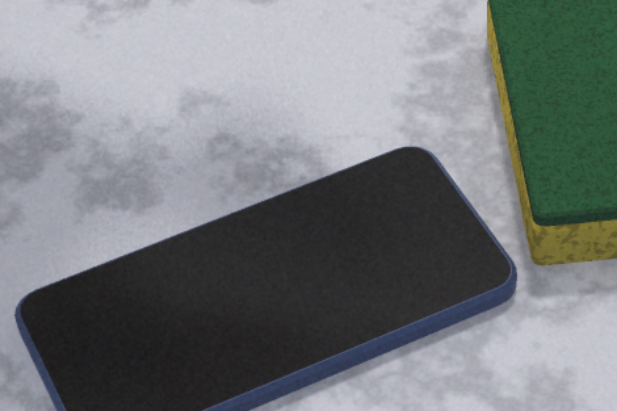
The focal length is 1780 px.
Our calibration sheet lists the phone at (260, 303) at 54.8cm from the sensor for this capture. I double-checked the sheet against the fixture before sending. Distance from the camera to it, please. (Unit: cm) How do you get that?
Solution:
Distance = 54.8 cm (your figure)
Answer: 54.8 cm
